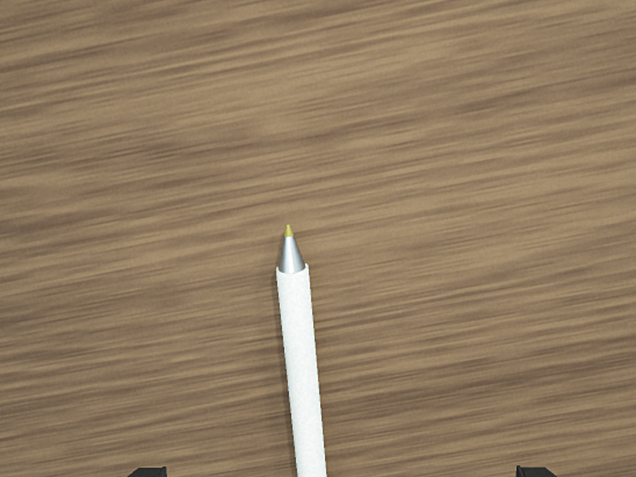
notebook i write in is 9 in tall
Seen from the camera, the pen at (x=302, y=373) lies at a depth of 7.3 in.
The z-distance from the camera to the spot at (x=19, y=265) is 7.4 in.
